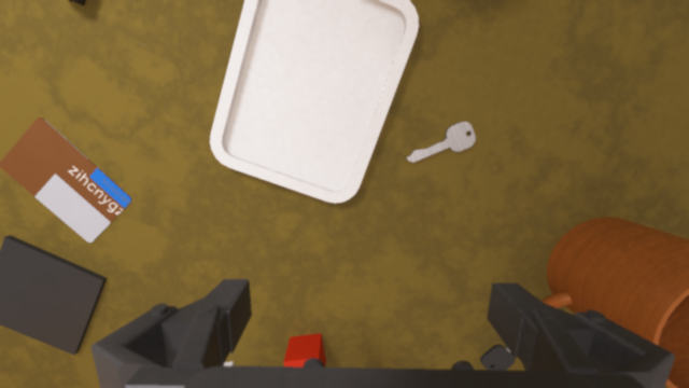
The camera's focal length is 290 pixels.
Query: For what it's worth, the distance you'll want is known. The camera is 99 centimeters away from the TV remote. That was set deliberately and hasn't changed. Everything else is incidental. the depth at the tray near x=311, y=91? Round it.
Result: Roughly 21 centimeters.
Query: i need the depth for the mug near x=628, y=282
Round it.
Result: Looks like 17 centimeters.
